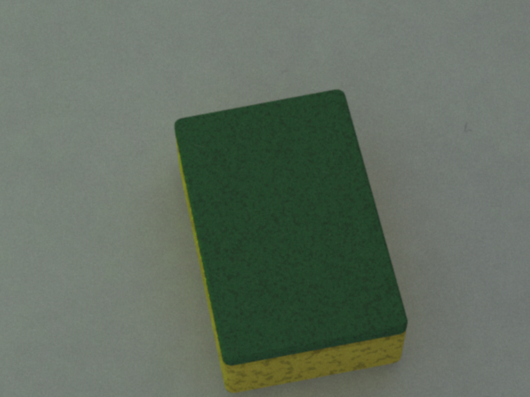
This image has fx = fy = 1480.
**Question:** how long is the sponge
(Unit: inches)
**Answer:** about 4.1 inches

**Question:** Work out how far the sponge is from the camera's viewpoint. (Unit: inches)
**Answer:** about 20.6 inches

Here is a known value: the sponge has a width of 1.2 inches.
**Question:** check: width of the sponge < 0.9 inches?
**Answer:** no

